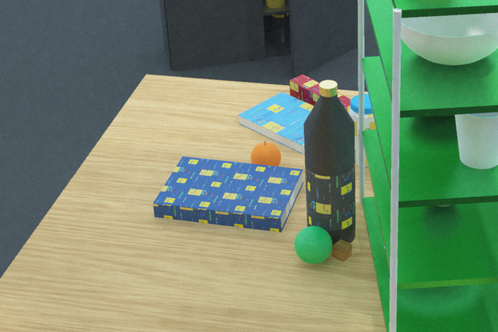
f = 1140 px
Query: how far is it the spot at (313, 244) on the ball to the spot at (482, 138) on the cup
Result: 0.44 meters
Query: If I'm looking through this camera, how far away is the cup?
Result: 1.65 meters
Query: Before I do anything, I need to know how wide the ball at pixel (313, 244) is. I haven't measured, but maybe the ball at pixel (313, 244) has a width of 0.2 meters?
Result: 0.06 meters
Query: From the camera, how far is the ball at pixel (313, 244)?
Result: 1.97 meters
